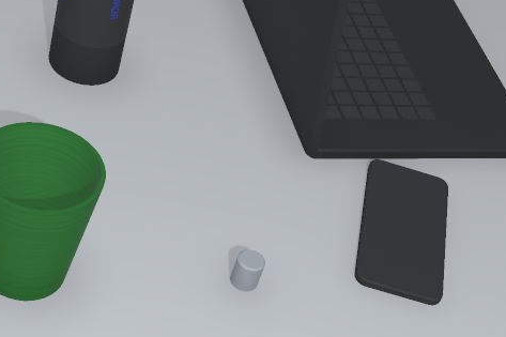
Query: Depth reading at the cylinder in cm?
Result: 88.9 cm
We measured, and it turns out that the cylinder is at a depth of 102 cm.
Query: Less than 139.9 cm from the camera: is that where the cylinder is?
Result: yes
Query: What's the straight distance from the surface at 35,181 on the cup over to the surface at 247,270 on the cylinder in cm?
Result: 18.9 cm
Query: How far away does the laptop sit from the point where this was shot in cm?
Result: 132.1 cm
